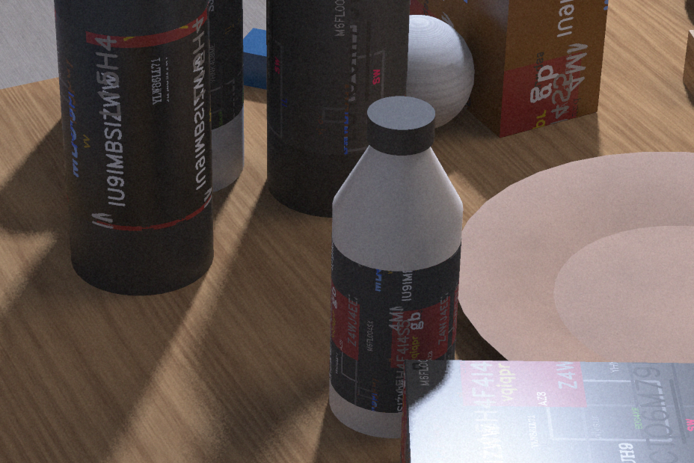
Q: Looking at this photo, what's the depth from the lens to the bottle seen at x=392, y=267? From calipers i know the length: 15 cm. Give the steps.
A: Real size = 15.0 cm (your figure)
Edges: (391, 438), (400, 97)
Apparent size = √((400 - 391)² + (438 - 97)²) = 341 px
Focal length ≈ 2150 px
Depth = focal length · real size / apparent size = 2150 · 15.0 / 341 = 94.6 cm
